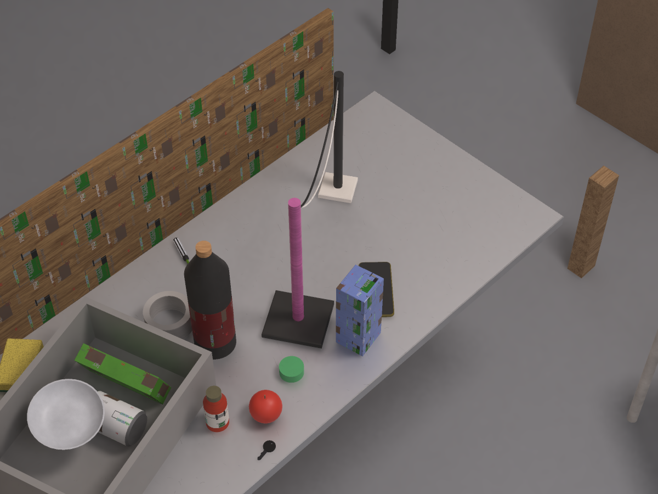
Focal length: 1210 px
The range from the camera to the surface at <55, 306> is 2.82 m.
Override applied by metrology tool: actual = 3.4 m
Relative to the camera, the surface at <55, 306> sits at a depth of 3.4 m.
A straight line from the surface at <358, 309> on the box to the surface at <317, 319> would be 0.22 m long.
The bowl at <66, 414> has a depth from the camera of 2.81 m.
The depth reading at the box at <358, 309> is 2.88 m.
